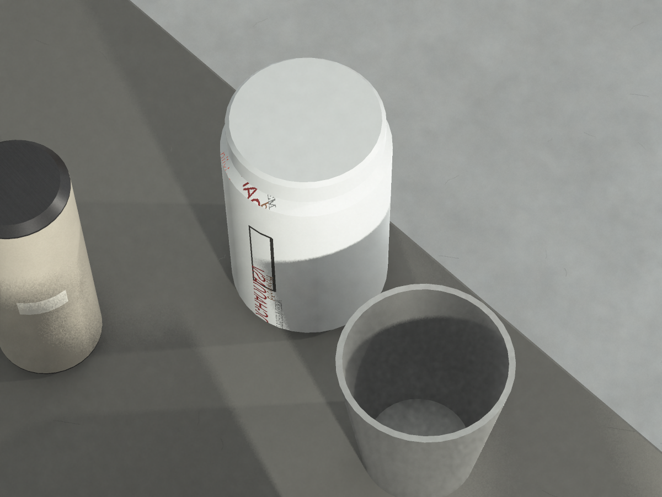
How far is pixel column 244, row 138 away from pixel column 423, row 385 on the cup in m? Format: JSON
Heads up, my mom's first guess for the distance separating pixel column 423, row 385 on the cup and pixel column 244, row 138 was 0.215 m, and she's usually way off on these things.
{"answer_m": 0.158}

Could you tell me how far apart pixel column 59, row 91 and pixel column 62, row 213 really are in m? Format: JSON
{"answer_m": 0.211}

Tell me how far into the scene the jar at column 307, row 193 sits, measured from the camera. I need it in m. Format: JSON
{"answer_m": 0.805}

